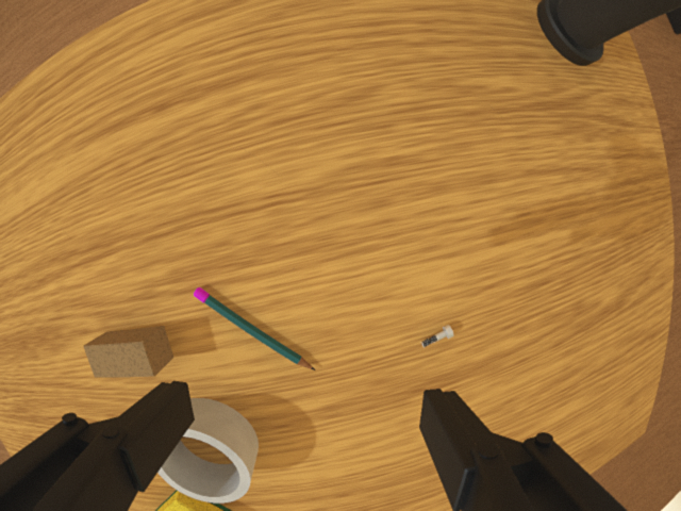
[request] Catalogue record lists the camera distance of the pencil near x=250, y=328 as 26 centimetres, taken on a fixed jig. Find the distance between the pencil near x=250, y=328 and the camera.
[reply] 26 centimetres.
